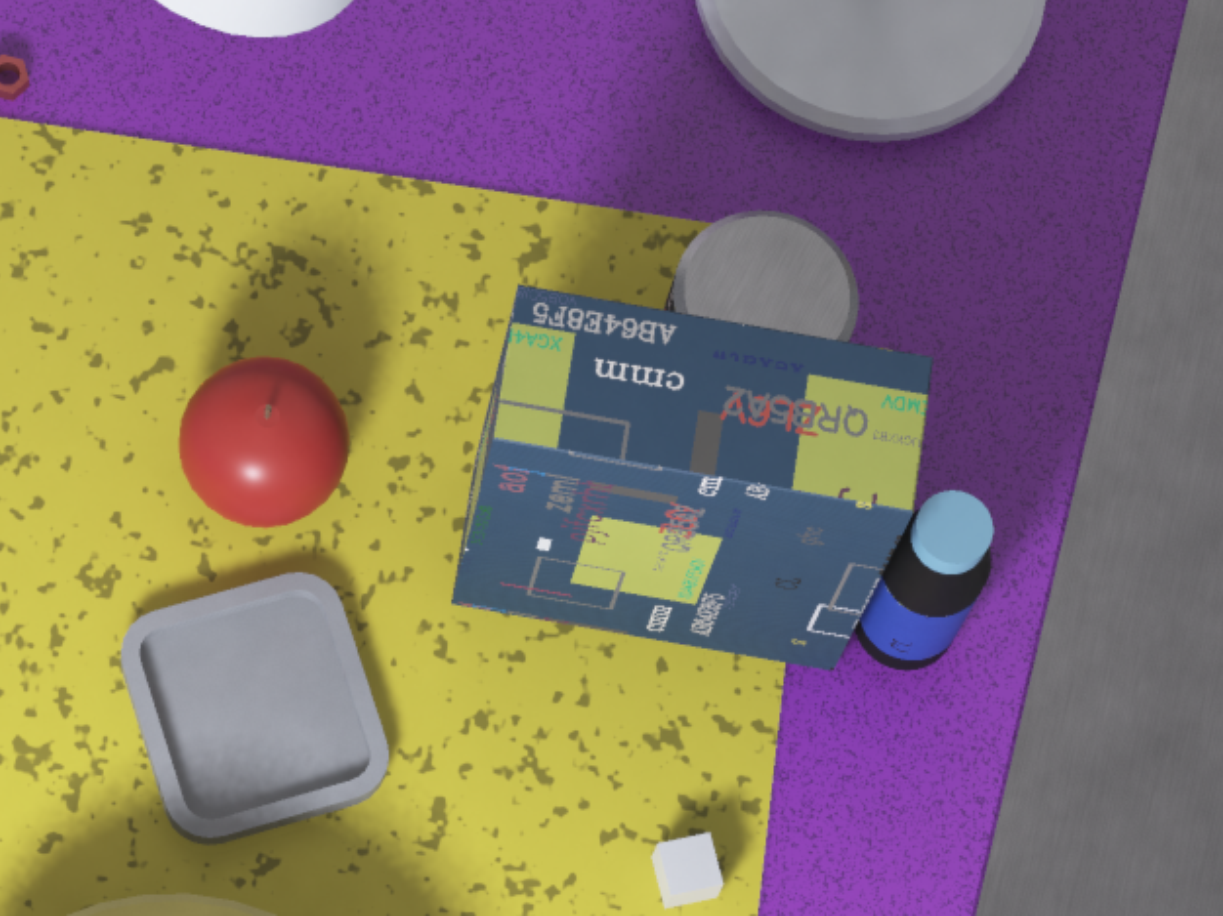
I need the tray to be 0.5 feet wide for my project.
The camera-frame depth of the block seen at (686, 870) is 6.7 feet.
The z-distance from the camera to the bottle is 6.6 feet.
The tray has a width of 0.3 feet.
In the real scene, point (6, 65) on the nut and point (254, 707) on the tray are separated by 1 foot, point to point.
